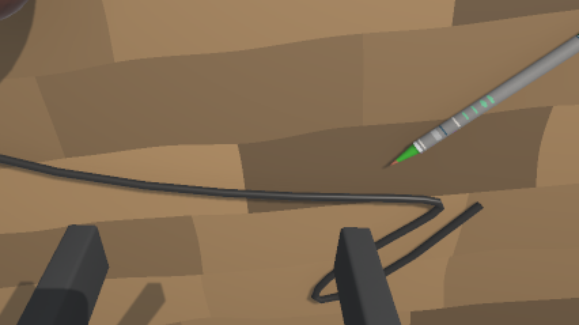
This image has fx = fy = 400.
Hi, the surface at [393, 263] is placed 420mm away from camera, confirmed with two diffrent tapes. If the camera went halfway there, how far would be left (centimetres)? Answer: 21 centimetres
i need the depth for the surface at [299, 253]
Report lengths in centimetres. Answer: approx. 40.9 centimetres
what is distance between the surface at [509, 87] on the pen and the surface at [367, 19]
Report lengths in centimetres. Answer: approx. 12.1 centimetres
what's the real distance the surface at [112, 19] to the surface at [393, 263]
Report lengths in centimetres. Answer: approx. 34.3 centimetres
